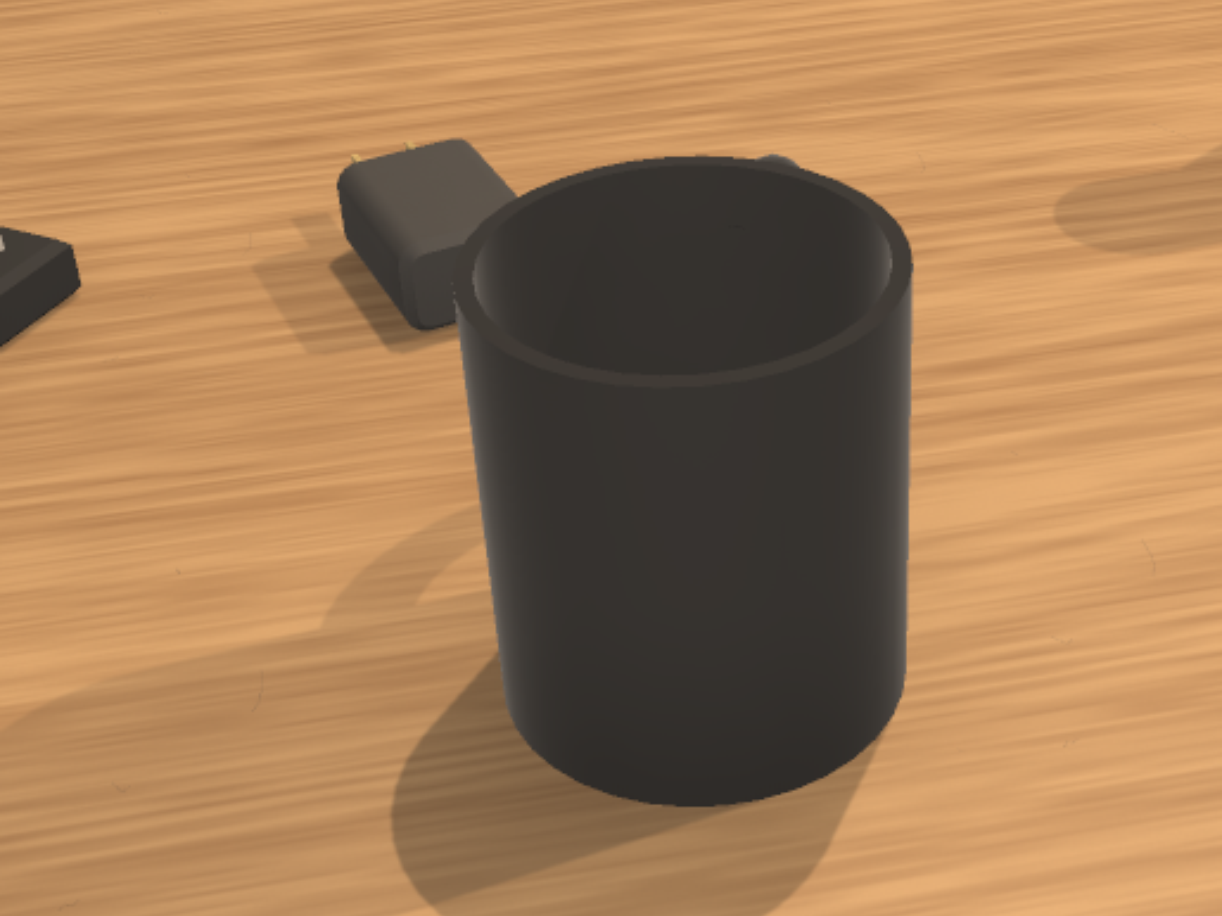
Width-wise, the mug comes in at 63 mm.
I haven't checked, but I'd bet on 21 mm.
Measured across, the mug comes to 63 mm.
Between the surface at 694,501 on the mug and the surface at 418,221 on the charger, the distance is 166 mm.
